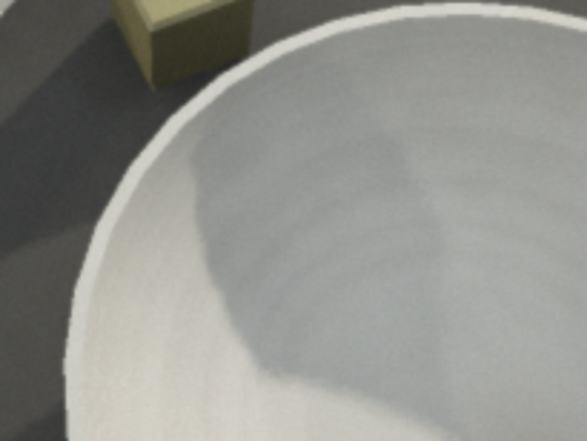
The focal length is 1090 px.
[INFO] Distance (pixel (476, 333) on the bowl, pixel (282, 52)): 7.6 centimeters.
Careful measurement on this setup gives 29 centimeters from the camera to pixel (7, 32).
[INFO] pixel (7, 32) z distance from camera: 29 centimeters.
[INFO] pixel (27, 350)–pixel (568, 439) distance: 12.5 centimeters.
